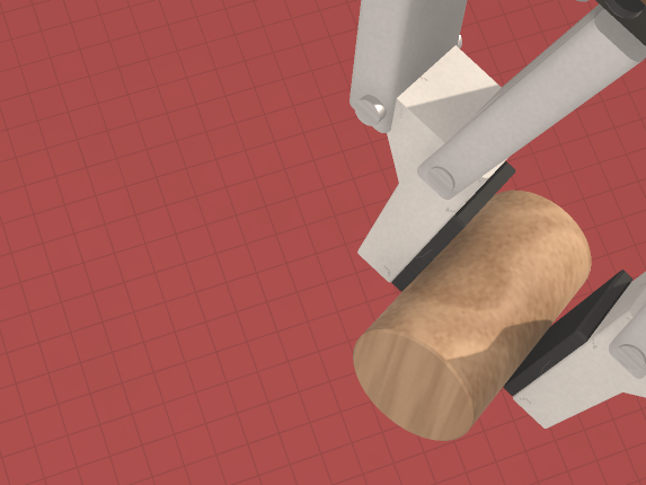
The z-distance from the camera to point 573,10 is 127.7 cm.
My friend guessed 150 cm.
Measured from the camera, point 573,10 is 127.7 cm away.
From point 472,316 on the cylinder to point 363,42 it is 4.9 cm.
